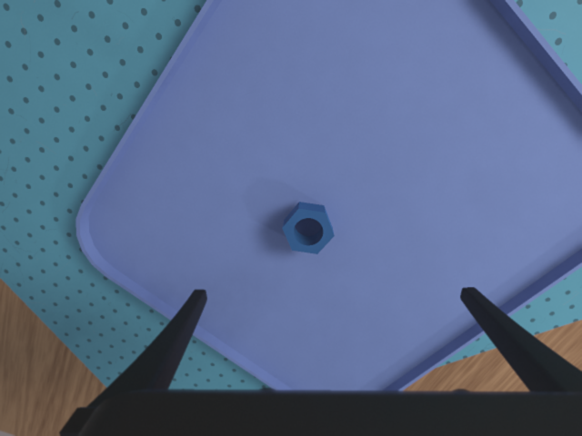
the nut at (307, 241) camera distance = 17 cm.
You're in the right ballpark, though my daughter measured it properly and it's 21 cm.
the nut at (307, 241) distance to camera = 21 cm.
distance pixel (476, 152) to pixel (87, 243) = 29 cm.
